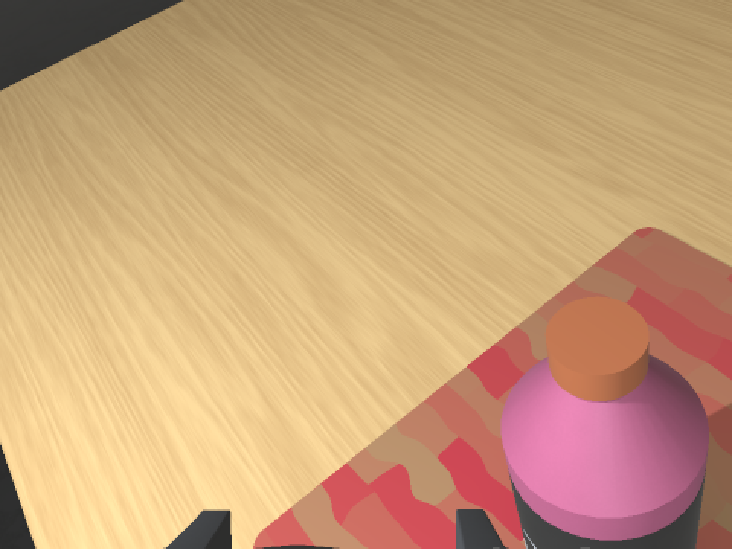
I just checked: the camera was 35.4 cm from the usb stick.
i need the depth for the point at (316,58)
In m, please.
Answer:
0.725
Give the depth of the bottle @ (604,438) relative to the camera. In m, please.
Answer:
0.232
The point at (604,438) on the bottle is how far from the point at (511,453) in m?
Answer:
0.037
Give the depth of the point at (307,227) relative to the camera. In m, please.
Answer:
0.554
